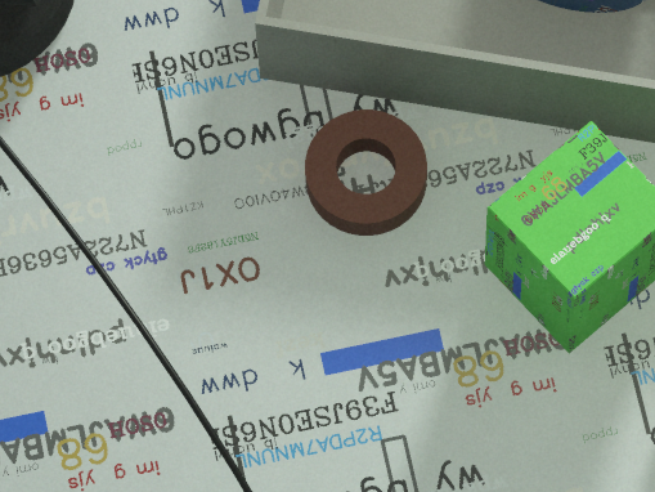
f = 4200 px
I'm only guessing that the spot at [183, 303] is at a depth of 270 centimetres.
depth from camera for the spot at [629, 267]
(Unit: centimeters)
218
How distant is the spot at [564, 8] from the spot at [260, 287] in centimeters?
23
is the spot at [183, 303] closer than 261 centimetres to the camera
Yes
